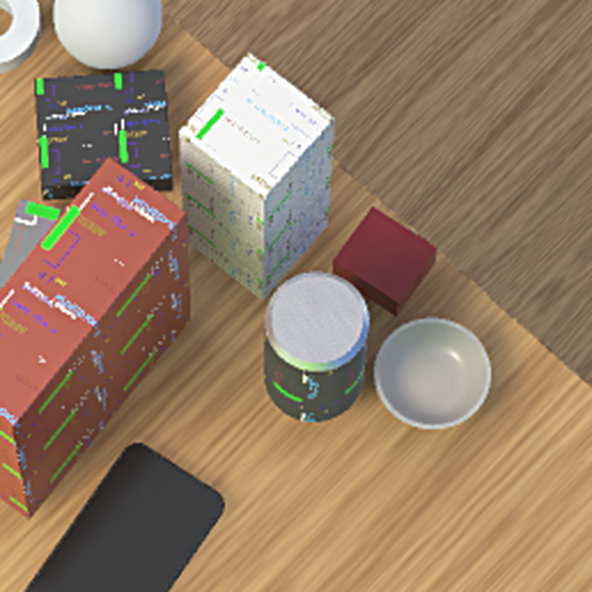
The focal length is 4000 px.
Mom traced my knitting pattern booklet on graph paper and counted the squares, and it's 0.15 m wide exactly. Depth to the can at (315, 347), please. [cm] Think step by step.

True size ≈ 6.4 cm
Opposite edges: (265, 347), (365, 347)
Size in the image = 365 - 265 = 100 px
Depth = focal length * true size / size in the image = 4000 * 6.4 / 100 = 256.0 cm
